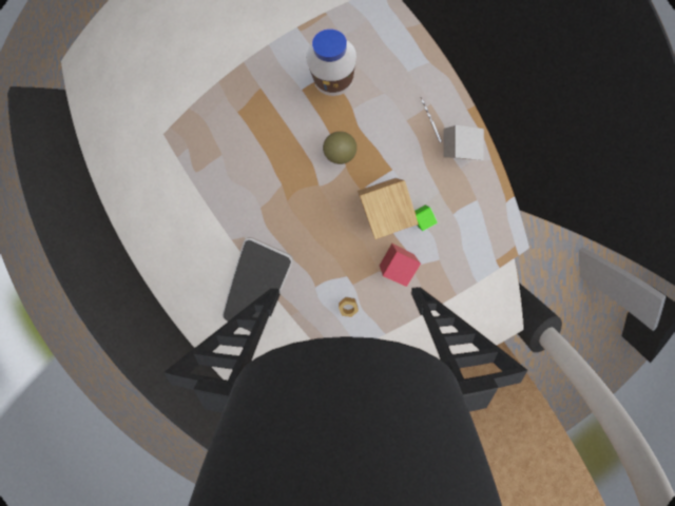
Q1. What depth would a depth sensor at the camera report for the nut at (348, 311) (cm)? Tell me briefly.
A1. Maybe 37.2 centimetres.

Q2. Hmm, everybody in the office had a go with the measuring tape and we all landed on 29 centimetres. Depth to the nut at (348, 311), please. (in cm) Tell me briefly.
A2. That's 29 centimetres.

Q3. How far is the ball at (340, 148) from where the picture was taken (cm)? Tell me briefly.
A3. It's 20.5 centimetres away.

